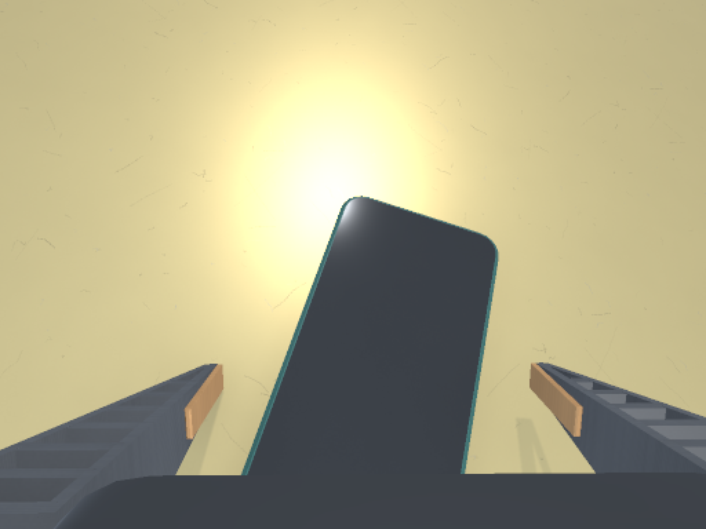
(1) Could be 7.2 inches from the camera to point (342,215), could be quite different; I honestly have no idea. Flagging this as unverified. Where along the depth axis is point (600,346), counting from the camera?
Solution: I'd say 7.2 inches.
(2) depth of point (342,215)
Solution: Roughly 7.3 inches from the viewpoint.
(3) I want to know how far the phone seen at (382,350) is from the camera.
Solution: That's 6.4 inches.
